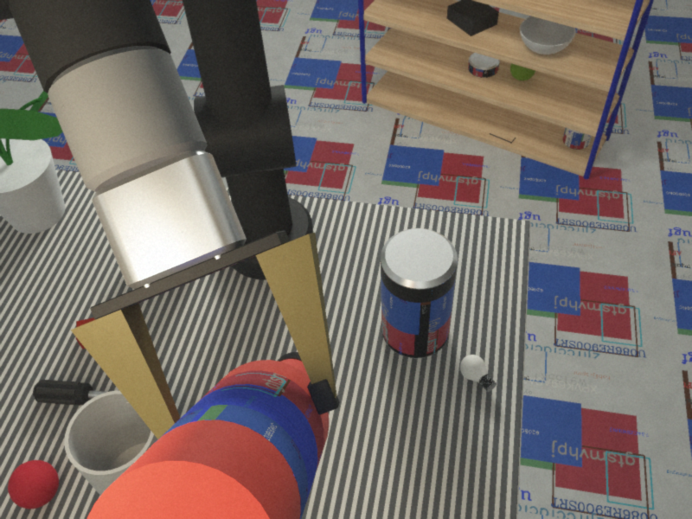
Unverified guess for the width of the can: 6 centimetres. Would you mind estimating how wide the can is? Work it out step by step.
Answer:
Distance ≈ 62.2 cm
Edges: (381, 293), (453, 293)
Apparent size = 453 − 381 = 72 px
Focal length ≈ 710 px
True size = distance × apparent size ÷ focal length = 62.2 × 72 ÷ 710 = 6.3 cm
